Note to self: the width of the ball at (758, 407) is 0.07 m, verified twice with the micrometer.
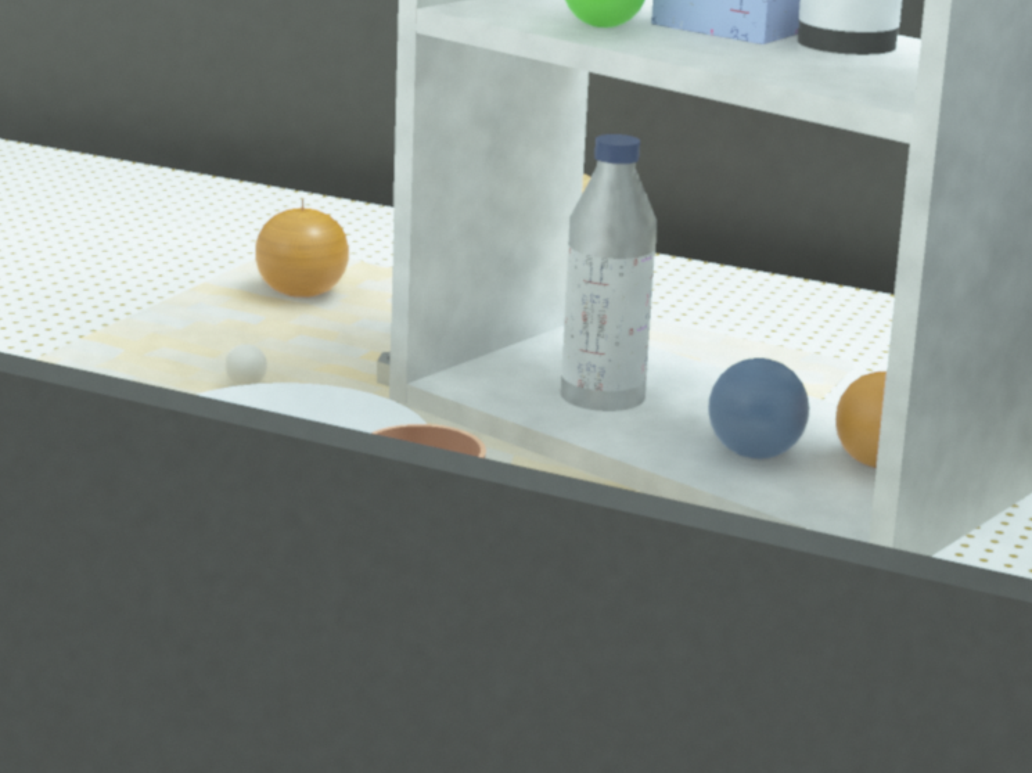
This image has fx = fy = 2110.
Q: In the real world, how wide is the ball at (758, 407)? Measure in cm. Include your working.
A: Real size = 7.0 cm, as given
Answer: 7.0 cm
